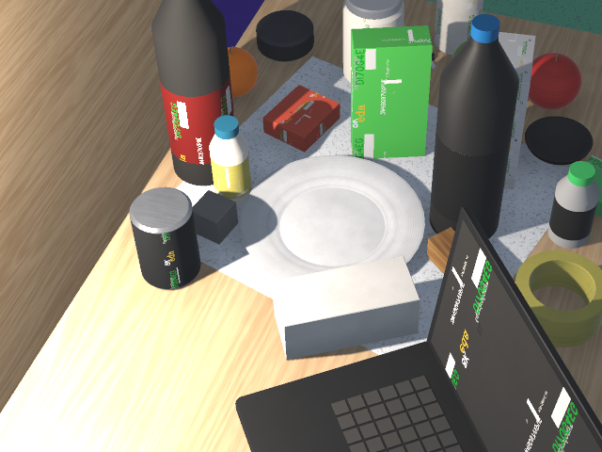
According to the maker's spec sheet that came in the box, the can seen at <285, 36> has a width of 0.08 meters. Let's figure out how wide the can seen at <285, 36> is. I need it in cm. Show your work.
True size = 8.0 cm (your figure)
So the width is 8.0 cm.
